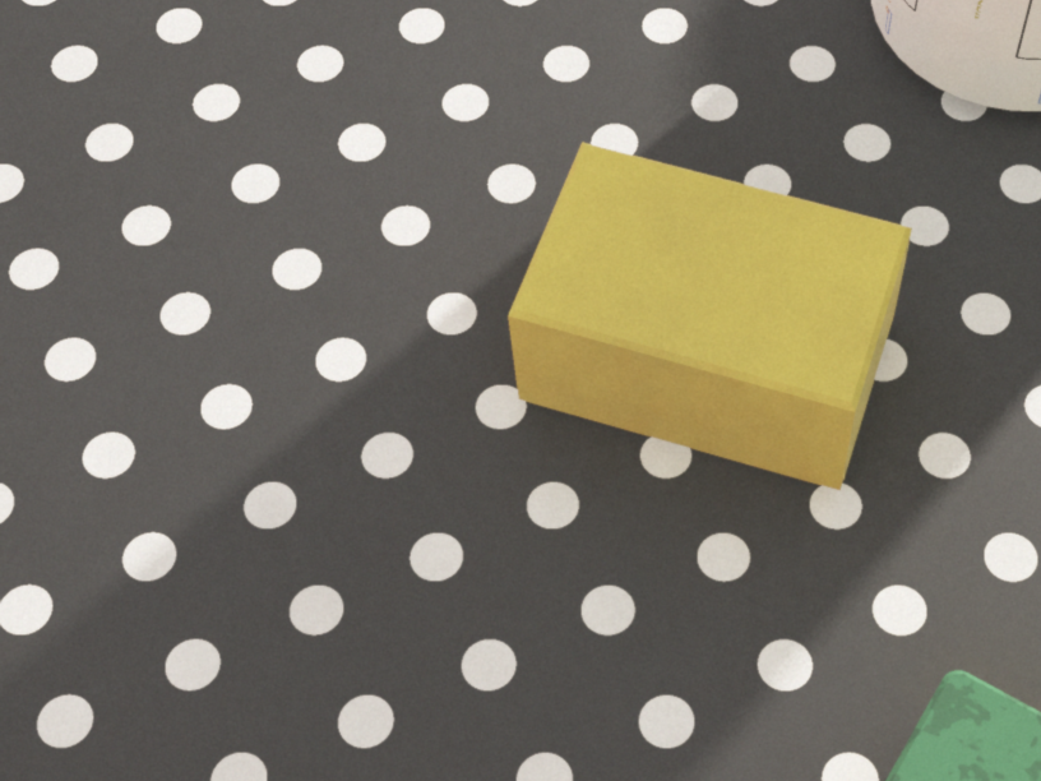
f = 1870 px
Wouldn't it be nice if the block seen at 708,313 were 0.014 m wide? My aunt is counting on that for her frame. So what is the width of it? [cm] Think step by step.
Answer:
Distance from the camera ≈ 34.5 cm
Opposite edges: (532, 261), (879, 360)
Size in the image = √((879 - 532)² + (360 - 261)²) = 361 px
Real size = distance from the camera · size in the image / focal length = 34.5 · 361 / 1870 = 6.7 cm
